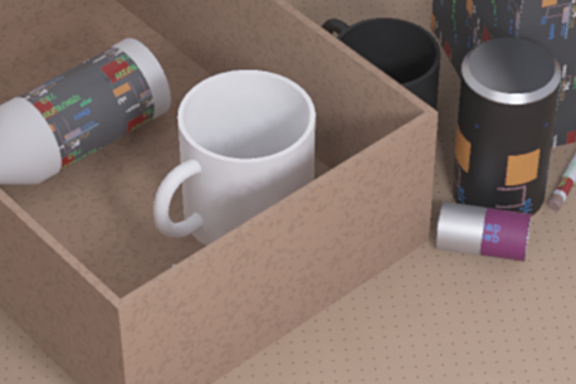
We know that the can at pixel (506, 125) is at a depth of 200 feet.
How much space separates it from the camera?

About 4.1 feet, going by the photo. Is 200 feet a typo?

